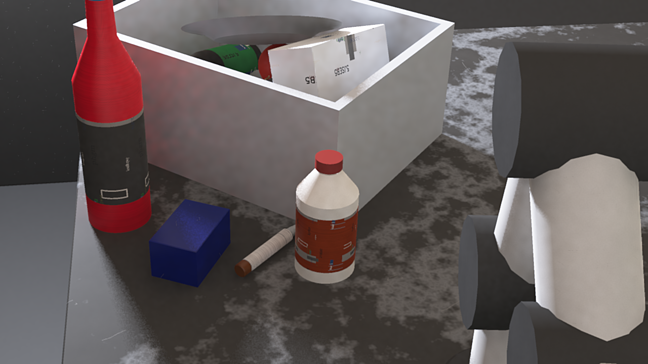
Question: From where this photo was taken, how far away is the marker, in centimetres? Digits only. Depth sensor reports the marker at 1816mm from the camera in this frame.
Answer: 181.6

